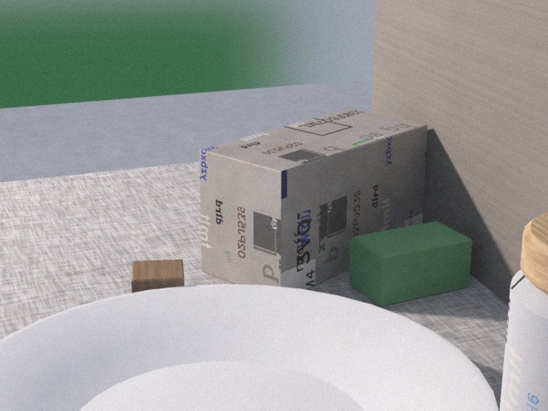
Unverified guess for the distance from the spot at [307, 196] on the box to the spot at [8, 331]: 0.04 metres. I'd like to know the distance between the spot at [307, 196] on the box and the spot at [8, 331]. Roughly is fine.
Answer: 0.17 metres
